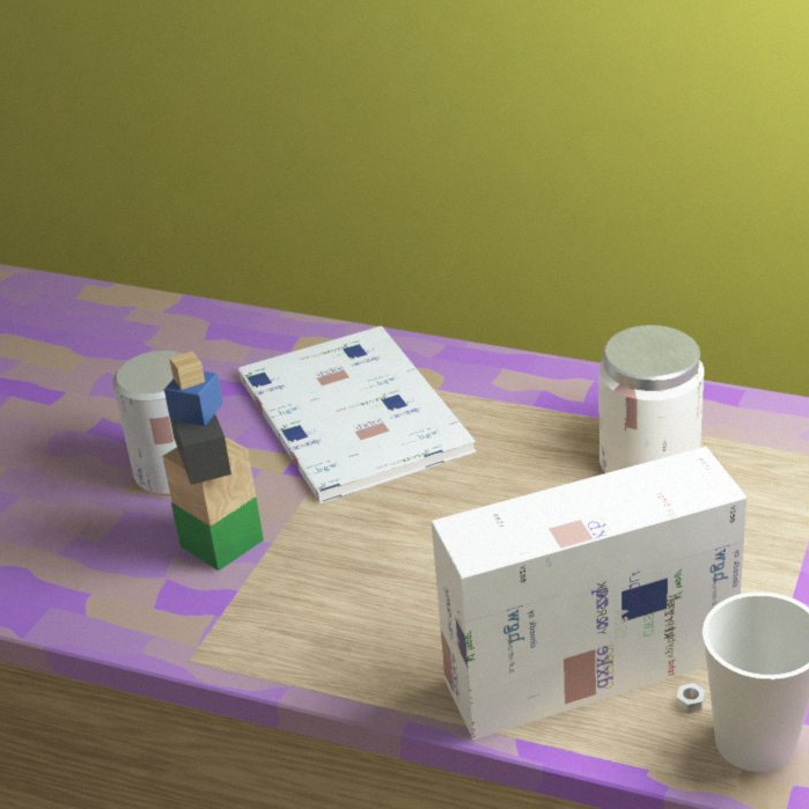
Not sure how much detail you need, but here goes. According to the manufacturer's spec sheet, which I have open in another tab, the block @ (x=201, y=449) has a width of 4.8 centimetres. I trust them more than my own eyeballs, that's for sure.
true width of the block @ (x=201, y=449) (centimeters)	4.8
